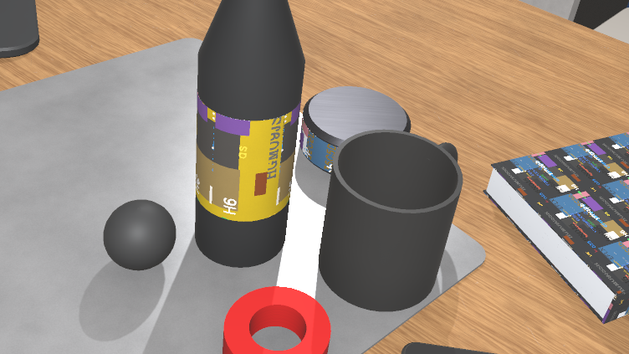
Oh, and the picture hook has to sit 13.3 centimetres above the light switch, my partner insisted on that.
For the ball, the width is 4.2 centimetres.
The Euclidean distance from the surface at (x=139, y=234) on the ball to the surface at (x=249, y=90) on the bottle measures 11.5 centimetres.
